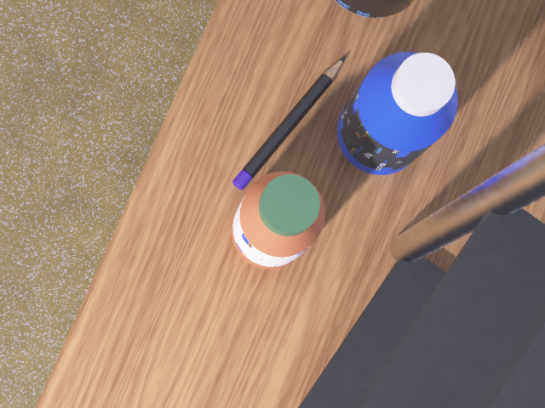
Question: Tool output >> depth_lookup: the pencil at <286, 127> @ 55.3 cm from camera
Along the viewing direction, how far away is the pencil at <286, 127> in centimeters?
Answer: 55.3

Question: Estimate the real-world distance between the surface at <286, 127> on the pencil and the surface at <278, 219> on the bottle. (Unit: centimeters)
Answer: 9.2

